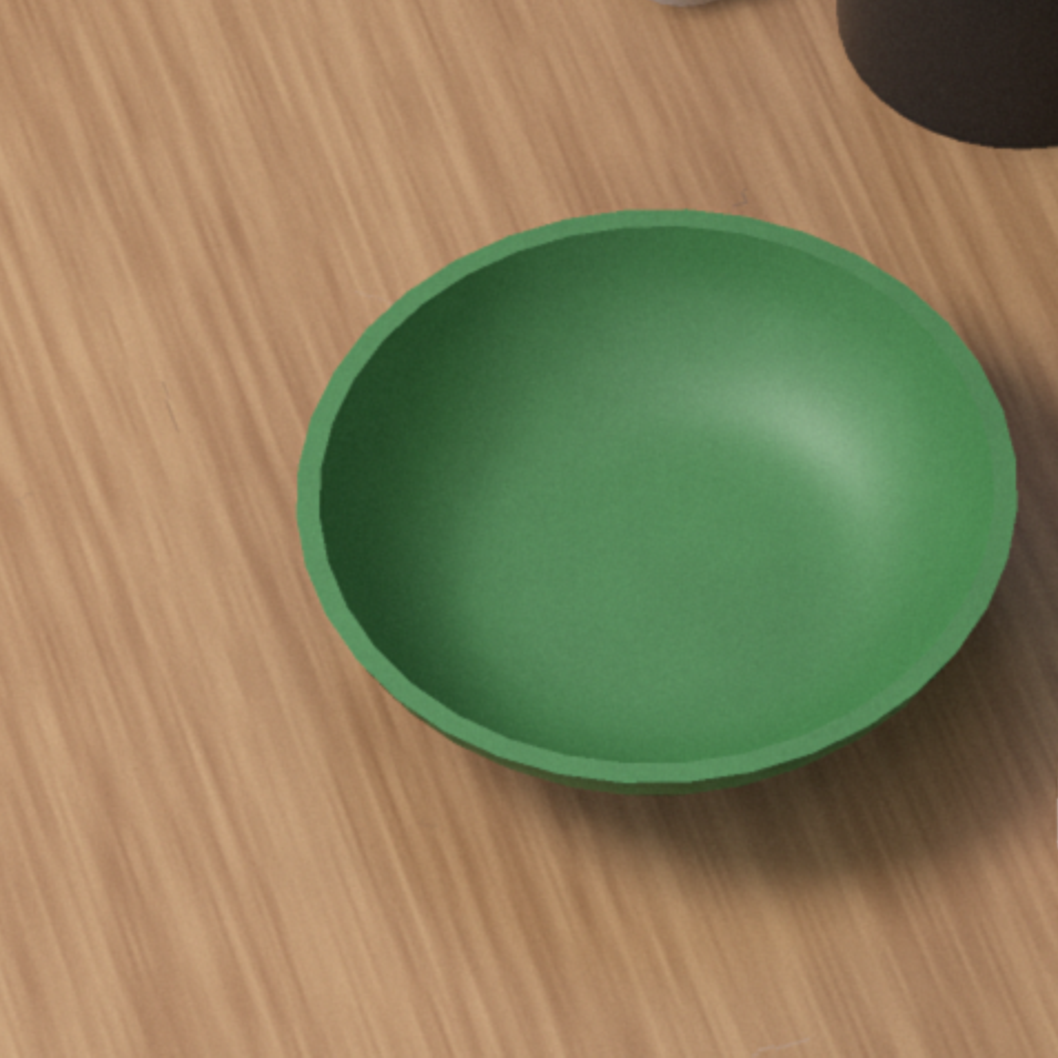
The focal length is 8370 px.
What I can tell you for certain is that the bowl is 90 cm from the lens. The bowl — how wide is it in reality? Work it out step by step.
Depth = 90.0 cm, as given
Edge pixels: (297, 514), (1013, 489)
Span in pixels = √((1013 − 297)² + (514 − 489)²) = 716 px
Real span = depth × span in pixels / focal length = 90.0 × 716 / 8370 = 7.7 cm
